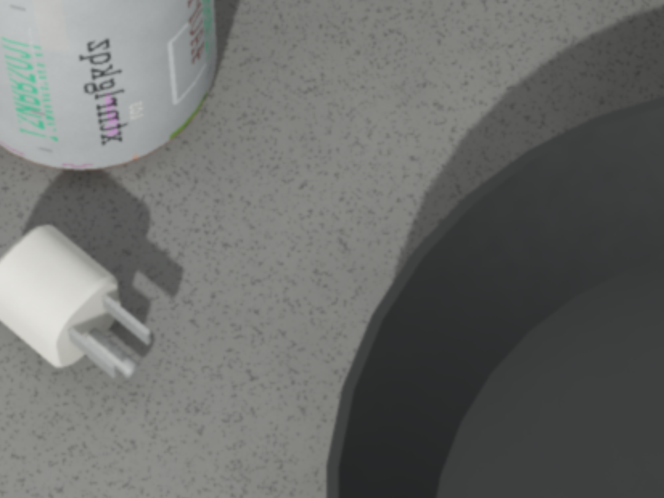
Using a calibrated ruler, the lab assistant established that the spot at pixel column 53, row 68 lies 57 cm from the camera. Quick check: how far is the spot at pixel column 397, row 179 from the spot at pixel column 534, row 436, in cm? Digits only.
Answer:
7.6
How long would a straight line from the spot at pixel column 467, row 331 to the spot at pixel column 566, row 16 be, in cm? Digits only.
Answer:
10.2
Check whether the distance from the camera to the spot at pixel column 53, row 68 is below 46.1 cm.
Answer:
No
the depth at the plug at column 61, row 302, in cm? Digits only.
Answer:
57.2
